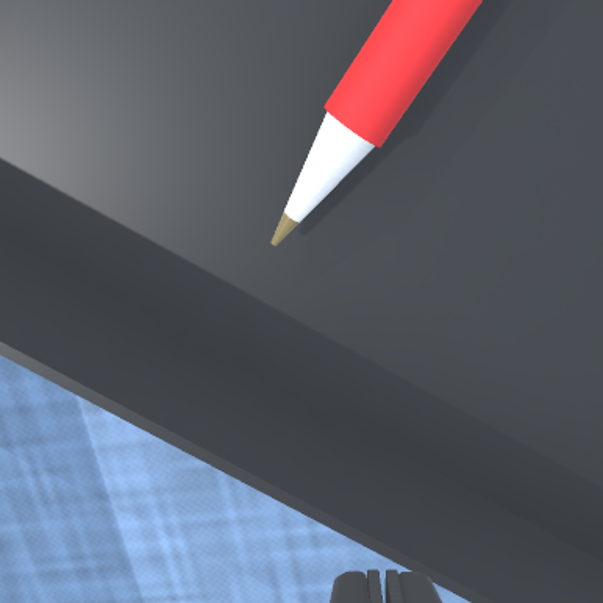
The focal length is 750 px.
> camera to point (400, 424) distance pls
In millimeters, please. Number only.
176
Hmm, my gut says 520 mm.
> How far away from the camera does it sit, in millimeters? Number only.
176
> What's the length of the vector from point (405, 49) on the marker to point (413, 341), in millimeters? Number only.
63
